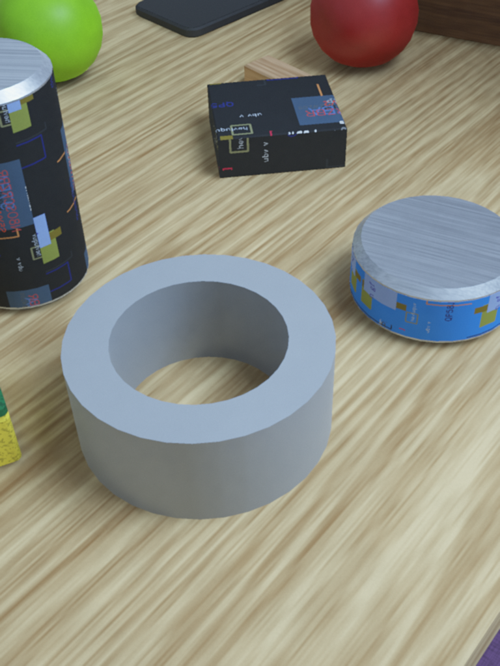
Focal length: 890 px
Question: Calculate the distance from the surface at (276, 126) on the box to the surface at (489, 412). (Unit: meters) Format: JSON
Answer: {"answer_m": 0.232}

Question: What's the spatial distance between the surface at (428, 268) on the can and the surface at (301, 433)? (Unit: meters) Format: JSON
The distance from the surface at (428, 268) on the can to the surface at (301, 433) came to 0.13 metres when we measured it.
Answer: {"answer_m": 0.13}

